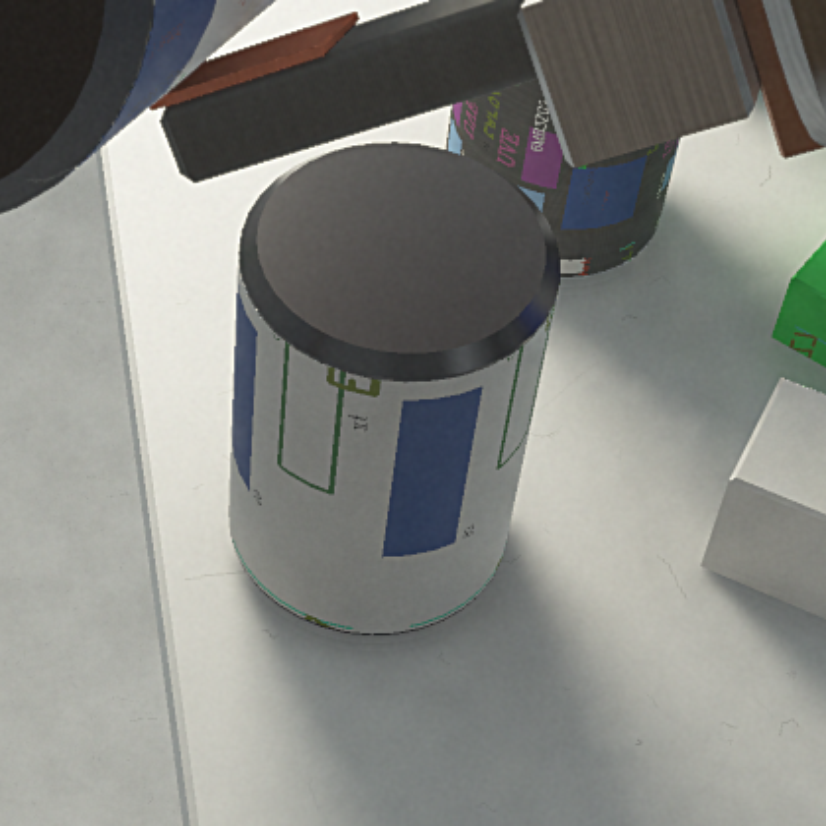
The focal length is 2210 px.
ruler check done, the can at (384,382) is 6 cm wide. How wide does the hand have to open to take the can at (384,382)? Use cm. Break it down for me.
Physical size: about 6.0 cm (as stated)
So the width is 6.0 cm.
